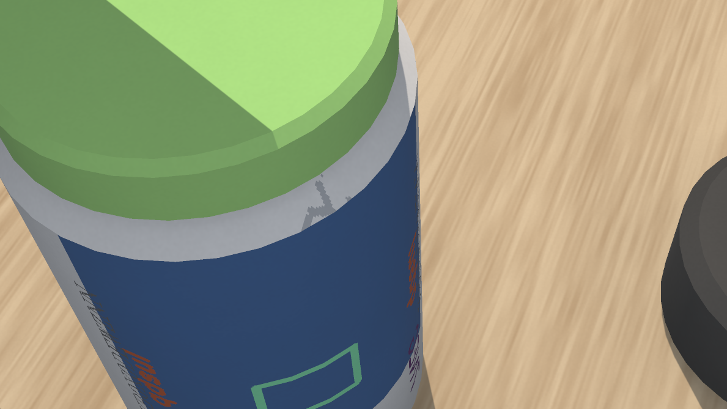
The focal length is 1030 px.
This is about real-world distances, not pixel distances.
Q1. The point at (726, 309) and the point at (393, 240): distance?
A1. 9.6 cm

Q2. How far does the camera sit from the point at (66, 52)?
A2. 16.8 cm

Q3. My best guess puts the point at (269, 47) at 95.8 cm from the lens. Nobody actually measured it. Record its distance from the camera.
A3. 16.6 cm

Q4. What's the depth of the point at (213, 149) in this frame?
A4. 15.3 cm

